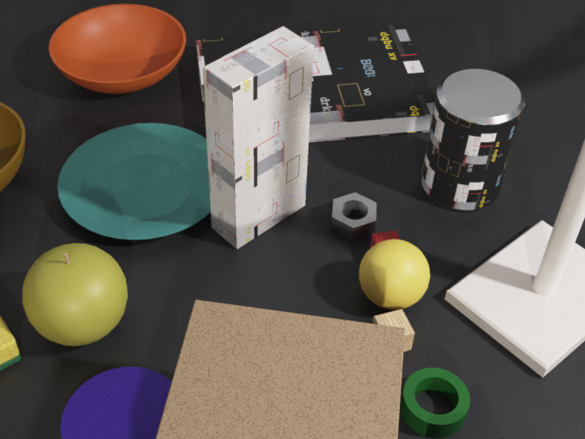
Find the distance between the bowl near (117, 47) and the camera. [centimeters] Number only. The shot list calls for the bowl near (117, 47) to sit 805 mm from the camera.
94.8
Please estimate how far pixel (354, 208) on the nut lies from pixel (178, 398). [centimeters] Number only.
30
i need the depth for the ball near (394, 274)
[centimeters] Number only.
67.3
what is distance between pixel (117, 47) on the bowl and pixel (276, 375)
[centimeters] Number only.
52.6
